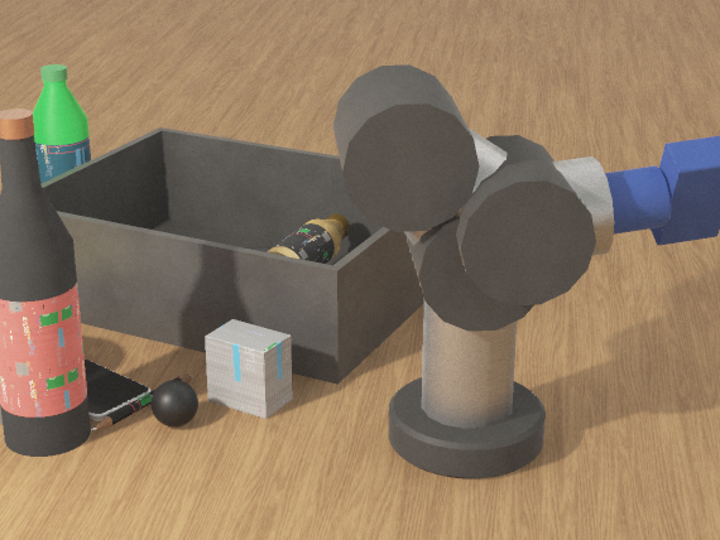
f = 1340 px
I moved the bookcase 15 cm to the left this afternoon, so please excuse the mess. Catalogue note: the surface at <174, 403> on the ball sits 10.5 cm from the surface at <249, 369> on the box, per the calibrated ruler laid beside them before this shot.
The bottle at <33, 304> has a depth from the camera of 155.9 cm.
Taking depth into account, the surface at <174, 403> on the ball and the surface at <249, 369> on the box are 10.5 cm apart.
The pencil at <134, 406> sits 173.3 cm from the camera.
